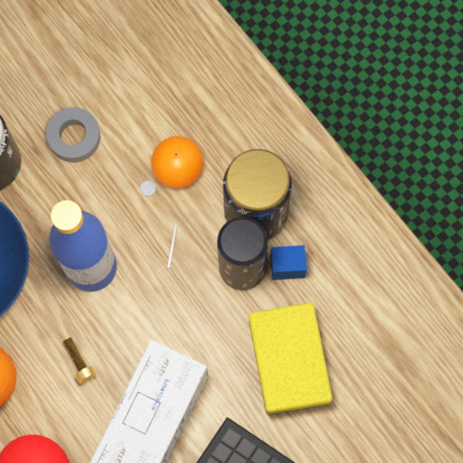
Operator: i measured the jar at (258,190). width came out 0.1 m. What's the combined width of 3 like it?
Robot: 0.3 m
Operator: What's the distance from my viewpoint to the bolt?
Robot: 2.06 m
